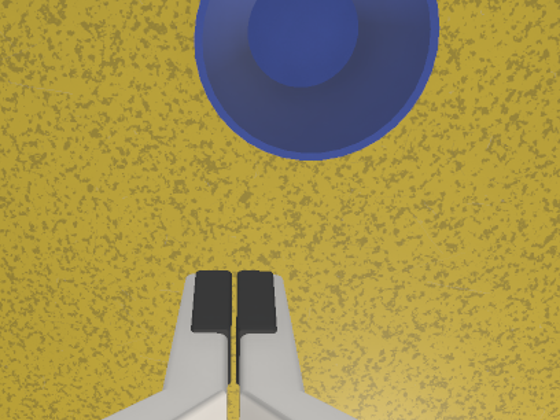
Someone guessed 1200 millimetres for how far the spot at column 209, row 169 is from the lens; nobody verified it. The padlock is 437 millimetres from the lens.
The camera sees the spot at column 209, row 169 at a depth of 298 millimetres.
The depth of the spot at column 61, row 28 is 270 millimetres.
